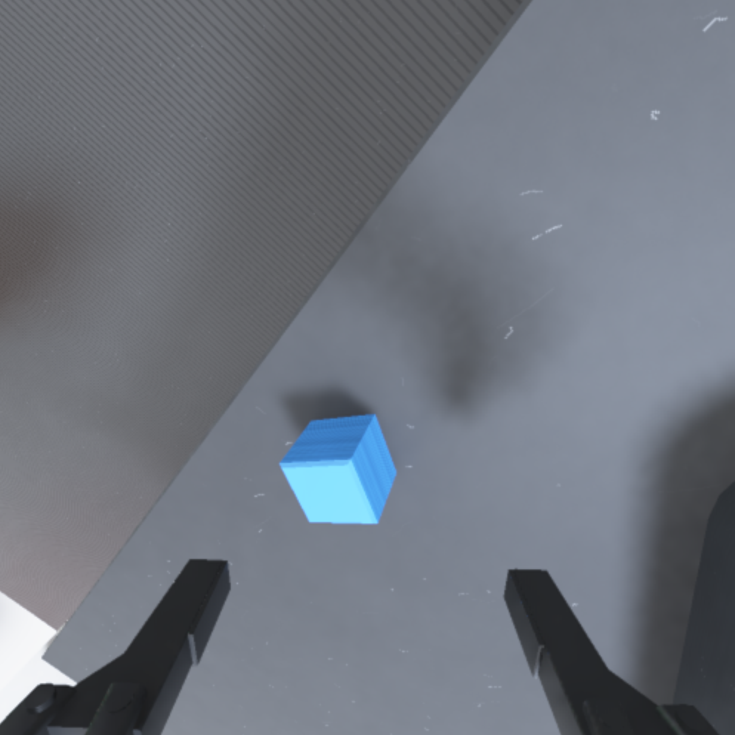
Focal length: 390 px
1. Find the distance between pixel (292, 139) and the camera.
77.3cm, roughly.
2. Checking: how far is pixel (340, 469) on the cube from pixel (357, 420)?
Straight line: 2.8cm.
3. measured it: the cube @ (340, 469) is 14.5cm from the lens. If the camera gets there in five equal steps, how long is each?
That would be 2.9cm.
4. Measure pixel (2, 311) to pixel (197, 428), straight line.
Straight line: 76.9cm.
